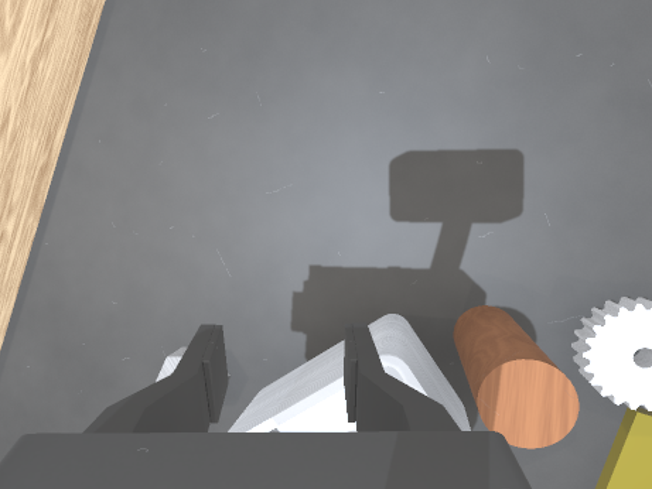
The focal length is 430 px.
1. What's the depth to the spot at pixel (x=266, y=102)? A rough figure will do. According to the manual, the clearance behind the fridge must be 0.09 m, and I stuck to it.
0.26 m
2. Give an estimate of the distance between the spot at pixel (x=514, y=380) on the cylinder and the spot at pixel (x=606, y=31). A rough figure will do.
0.19 m
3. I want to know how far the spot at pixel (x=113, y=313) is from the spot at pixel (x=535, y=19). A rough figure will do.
0.32 m
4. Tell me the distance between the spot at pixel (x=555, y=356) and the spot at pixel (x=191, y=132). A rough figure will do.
0.26 m
